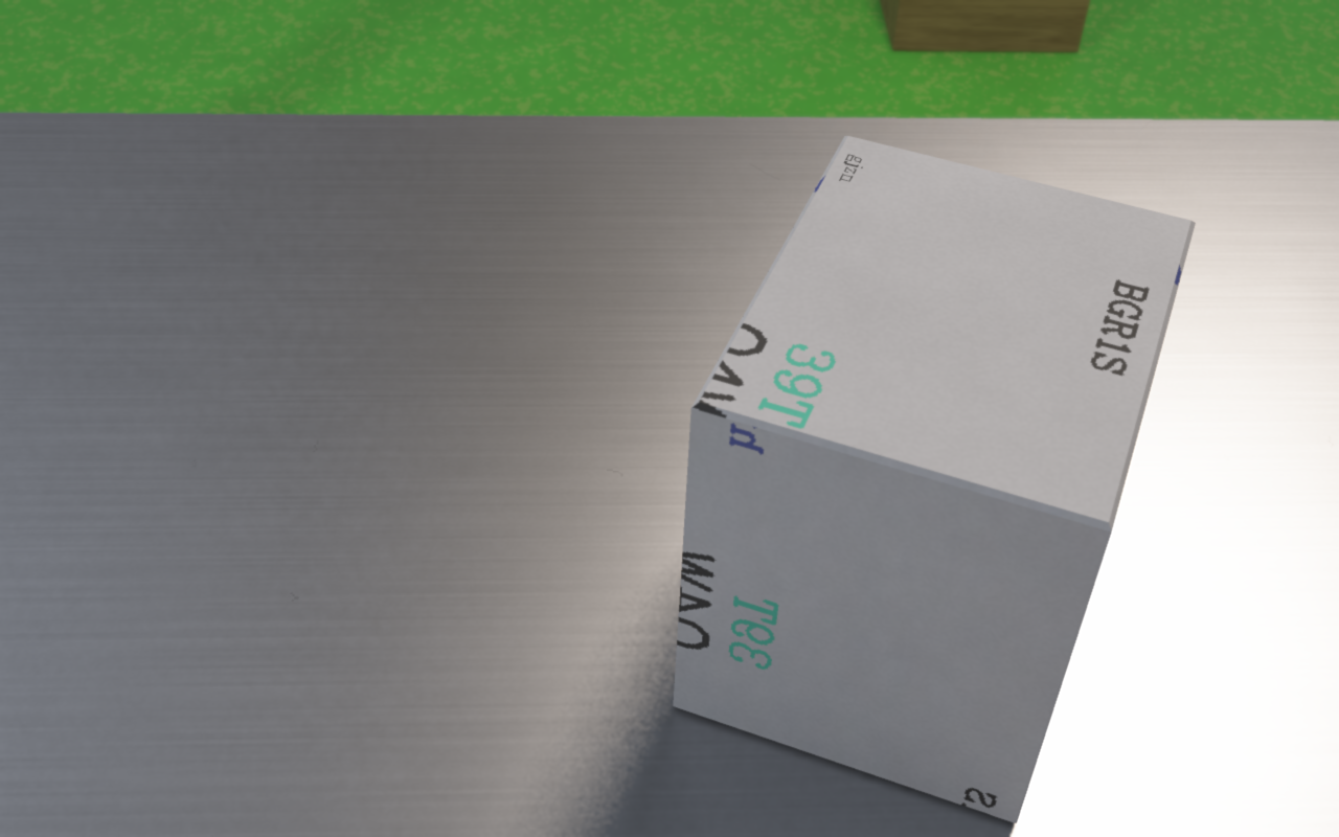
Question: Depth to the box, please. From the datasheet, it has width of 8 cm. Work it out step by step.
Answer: Actual size = 8.0 cm (given)
Edge pixels: (701, 391), (1113, 525)
Apparent size = √((1113 − 701)² + (525 − 391)²) = 433 px
Focal length ≈ 1660 px
Distance = focal length × actual size / apparent size = 1660 × 8.0 / 433 = 30.7 cm
